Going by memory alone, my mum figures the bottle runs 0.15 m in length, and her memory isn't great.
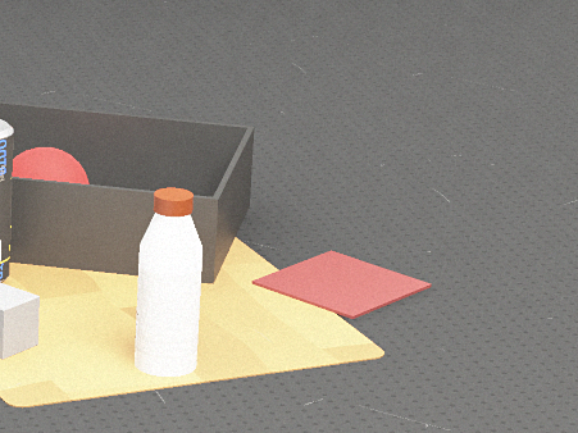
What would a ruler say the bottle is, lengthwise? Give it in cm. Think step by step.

Depth ≈ 239.5 cm
Edge pixels: (164, 376), (173, 189)
Apparent size = √((173 − 164)² + (376 − 189)²) = 187 px
Focal length ≈ 3110 px
Real size = depth × apparent size ÷ focal length = 239.5 × 187 ÷ 3110 = 14.4 cm
